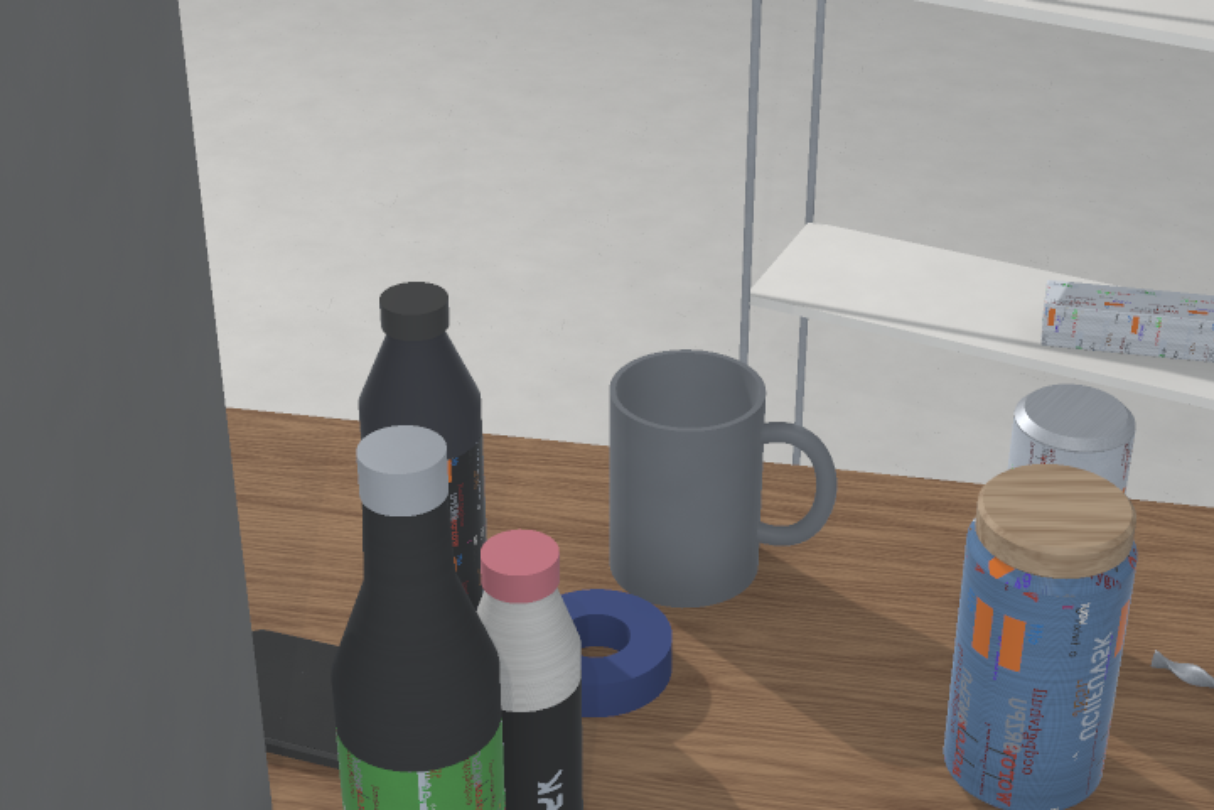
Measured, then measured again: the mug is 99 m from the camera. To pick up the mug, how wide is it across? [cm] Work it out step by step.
99 m can't be right, so I'll go by the picture.
Distance ≈ 98.9 cm
Opposite edges: (609, 478), (835, 478)
Apparent size = 835 - 609 = 226 px
Focal length ≈ 2080 px
Physical size = distance * apparent size / focal length = 98.9 * 226 / 2080 = 10.7 cm
